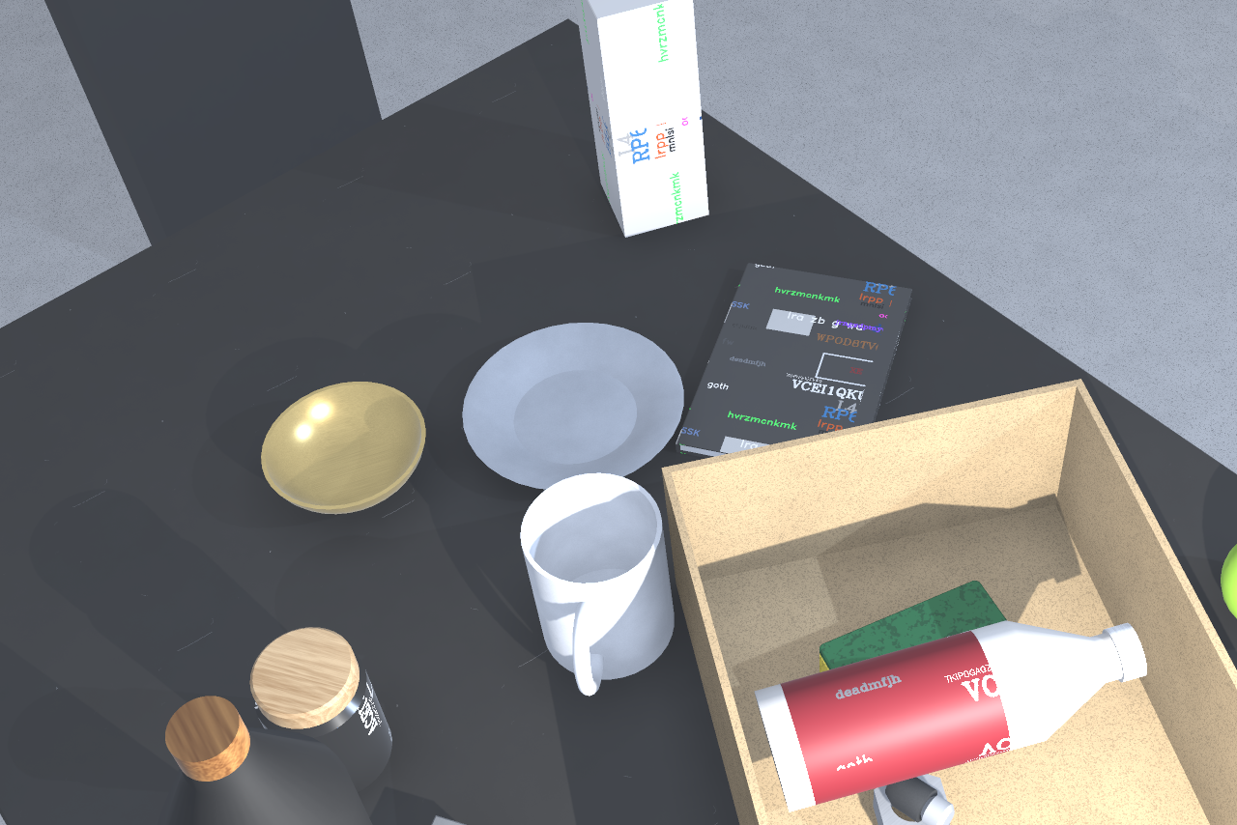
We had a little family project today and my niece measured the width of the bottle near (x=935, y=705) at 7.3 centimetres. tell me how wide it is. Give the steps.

Physical size ≈ 7.3 cm (given)
There's nothing to calculate: the width is 7.3 cm.
